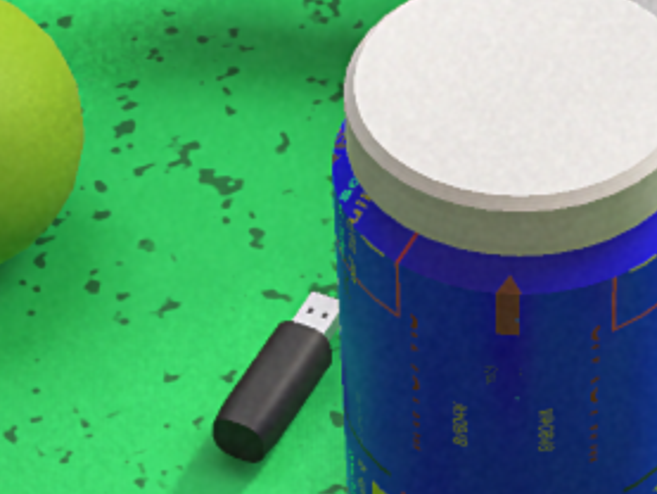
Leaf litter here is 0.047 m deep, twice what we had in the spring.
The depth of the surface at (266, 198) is 0.852 m.
